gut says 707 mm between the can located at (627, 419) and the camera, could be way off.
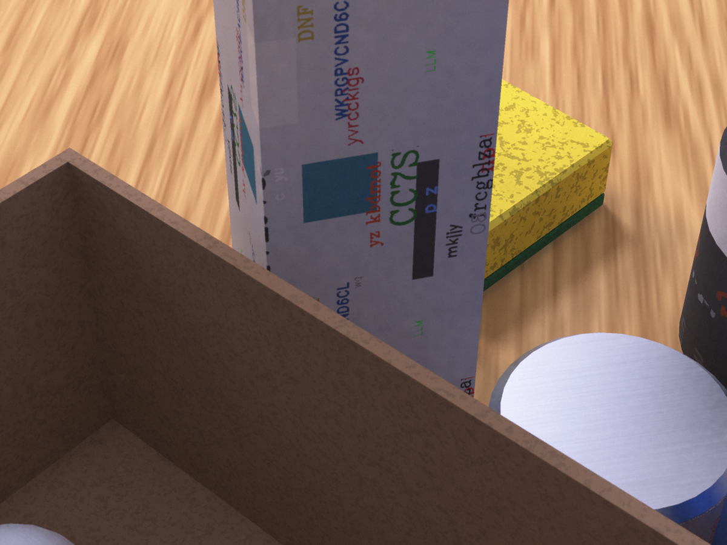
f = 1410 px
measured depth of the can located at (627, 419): 463 mm
